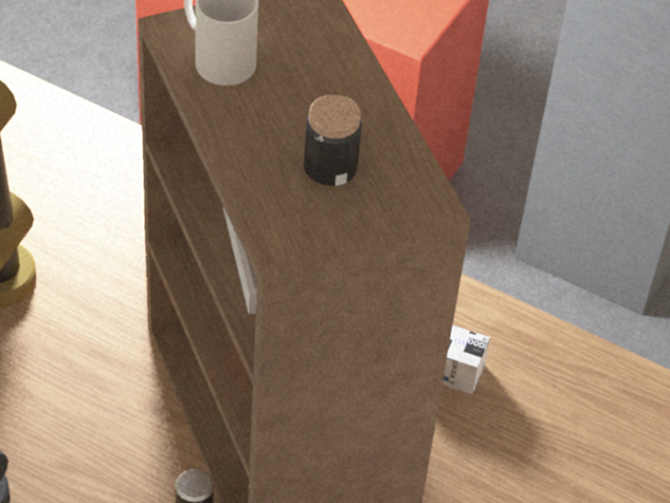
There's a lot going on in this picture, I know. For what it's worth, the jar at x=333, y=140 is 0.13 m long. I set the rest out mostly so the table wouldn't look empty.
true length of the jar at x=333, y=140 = 0.13 m
